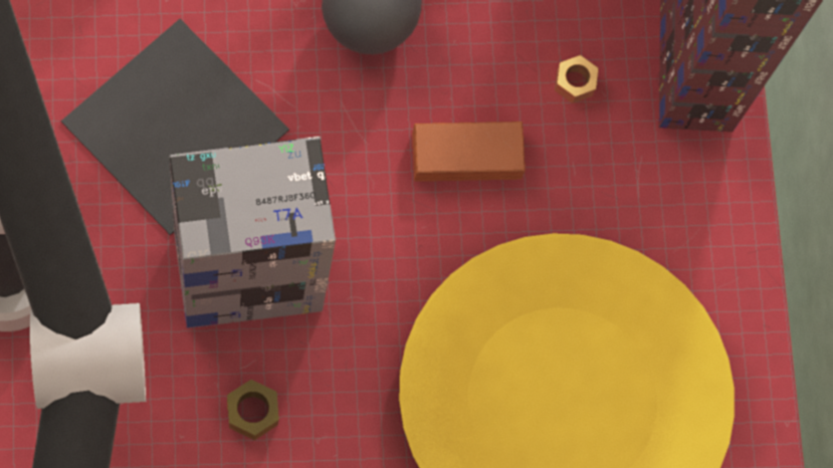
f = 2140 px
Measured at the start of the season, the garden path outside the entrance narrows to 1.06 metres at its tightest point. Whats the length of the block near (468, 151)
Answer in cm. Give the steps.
Distance from the camera ~ 141.9 cm
Endpoints: (413, 152), (524, 150)
Span in pixels = sqrt((524 - 413)**2 + (152 - 150)**2) = 111 px
Real span = distance from the camera * span in pixels / focal length = 141.9 * 111 / 2140 = 7.4 cm
